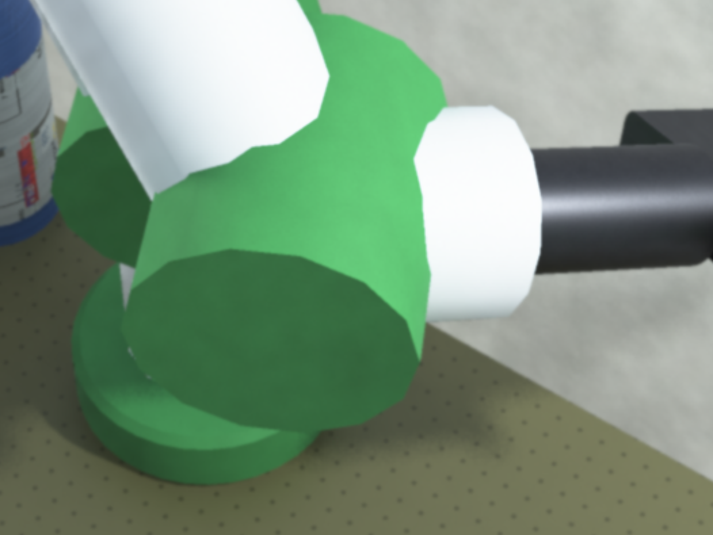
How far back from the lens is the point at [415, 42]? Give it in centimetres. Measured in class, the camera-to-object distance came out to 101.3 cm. 101.3
